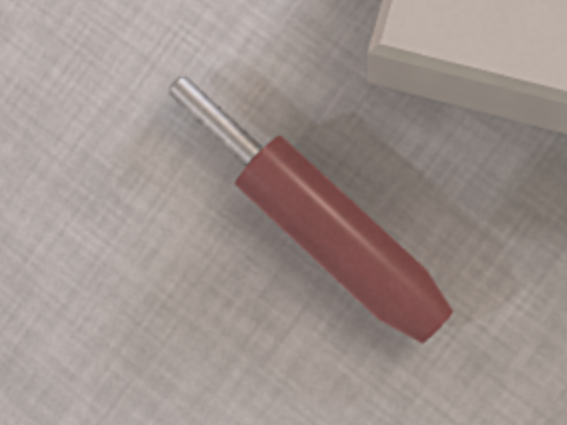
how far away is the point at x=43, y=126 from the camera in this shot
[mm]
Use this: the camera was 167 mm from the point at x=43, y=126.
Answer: 167 mm
